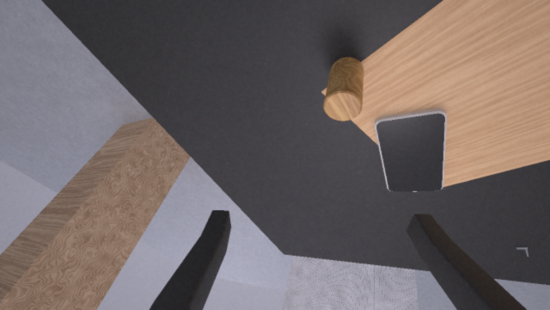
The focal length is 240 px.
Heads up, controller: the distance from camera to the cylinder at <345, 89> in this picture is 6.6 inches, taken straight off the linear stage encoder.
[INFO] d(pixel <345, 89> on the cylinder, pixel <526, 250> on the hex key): 14.9 inches.
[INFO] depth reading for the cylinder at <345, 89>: 6.6 inches.
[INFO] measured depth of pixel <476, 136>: 8.7 inches.
